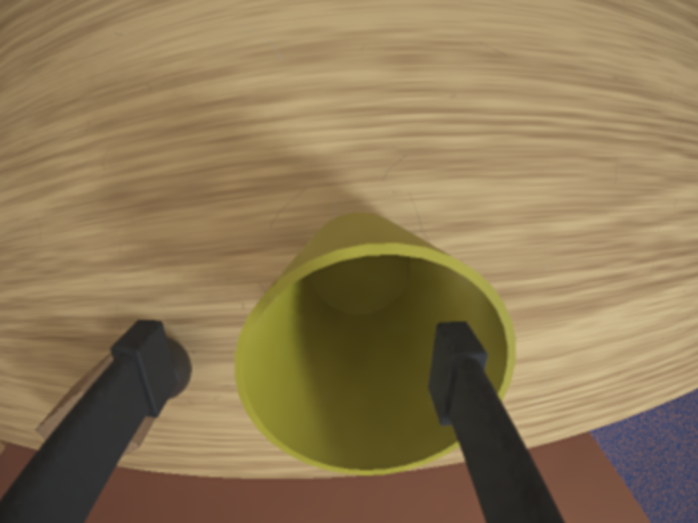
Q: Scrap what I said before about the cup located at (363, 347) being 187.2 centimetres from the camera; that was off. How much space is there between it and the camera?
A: about 19.2 centimetres
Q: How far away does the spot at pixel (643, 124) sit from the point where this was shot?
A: about 18.9 centimetres
